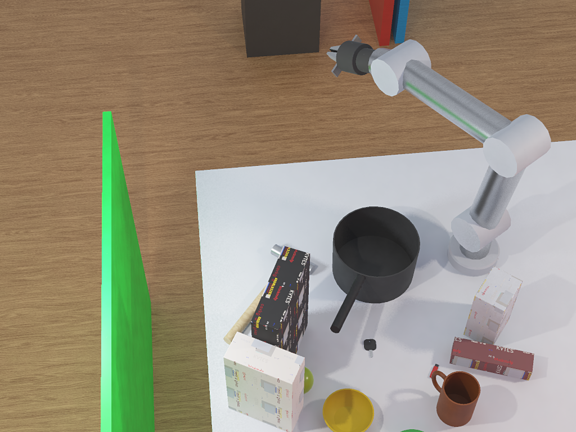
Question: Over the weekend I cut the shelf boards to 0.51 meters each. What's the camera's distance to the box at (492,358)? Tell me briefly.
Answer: The depth is 2.16 meters.

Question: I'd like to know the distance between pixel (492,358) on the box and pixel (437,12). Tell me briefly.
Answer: 1.99 meters

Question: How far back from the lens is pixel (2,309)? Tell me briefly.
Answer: 3.01 meters or so.

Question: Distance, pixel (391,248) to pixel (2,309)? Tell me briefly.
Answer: Around 1.31 meters, point to point.

